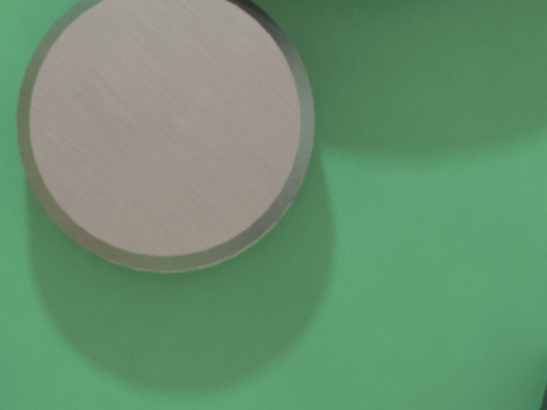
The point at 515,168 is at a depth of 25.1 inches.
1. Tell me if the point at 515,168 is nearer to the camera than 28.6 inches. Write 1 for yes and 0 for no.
1
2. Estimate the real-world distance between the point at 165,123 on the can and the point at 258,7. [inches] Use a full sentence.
The 3D distance between the point at 165,123 on the can and the point at 258,7 comes to 1.2 inches.
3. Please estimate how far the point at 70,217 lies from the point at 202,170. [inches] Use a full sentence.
The 3D distance between the point at 70,217 and the point at 202,170 comes to 1.1 inches.
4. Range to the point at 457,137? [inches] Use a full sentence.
The range from the camera to the point at 457,137 is 25.1 inches.
